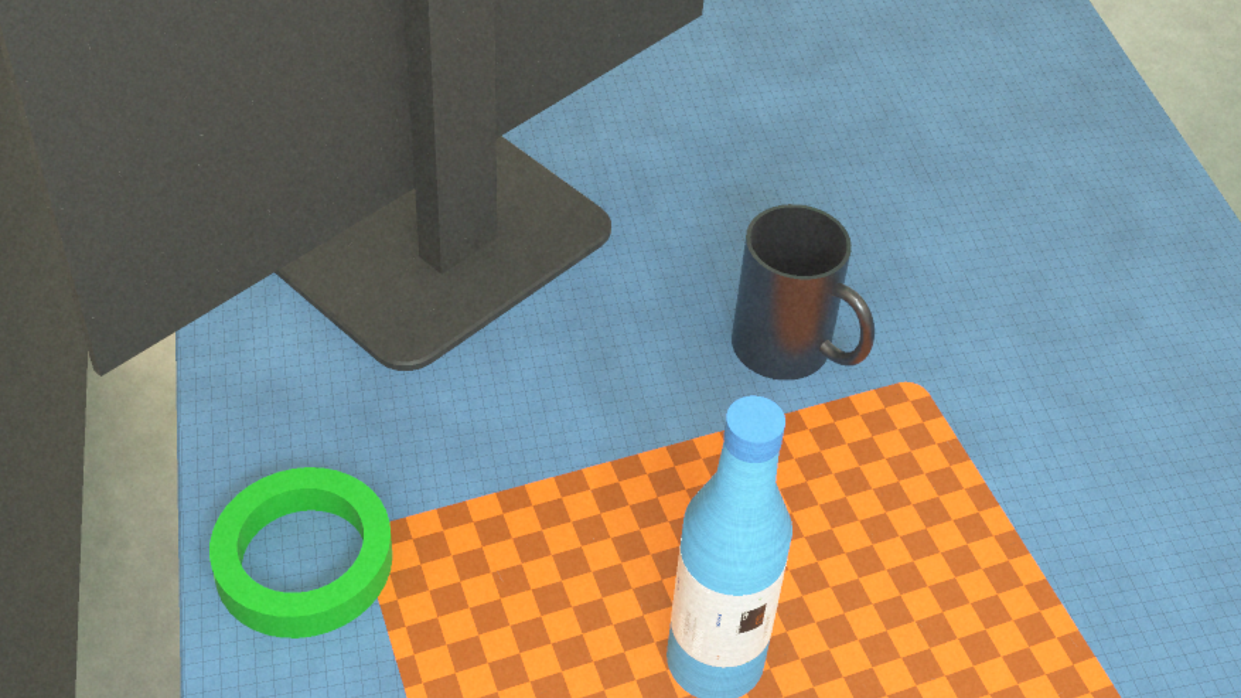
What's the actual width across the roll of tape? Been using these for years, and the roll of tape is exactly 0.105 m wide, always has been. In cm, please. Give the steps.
Real size ≈ 10.5 cm (as stated)
Answer: 10.5 cm
